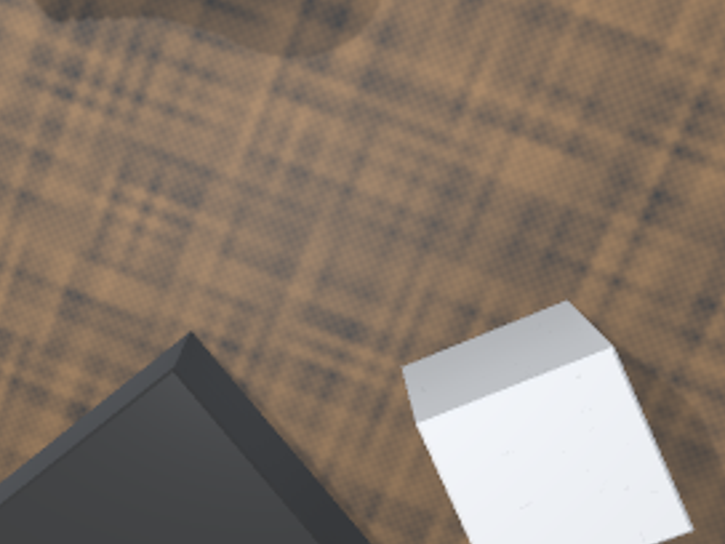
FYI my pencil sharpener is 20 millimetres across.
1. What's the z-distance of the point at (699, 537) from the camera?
About 279 millimetres.
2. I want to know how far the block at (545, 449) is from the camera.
About 228 millimetres.
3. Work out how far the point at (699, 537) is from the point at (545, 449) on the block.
About 73 millimetres.
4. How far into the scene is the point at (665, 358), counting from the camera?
About 270 millimetres.
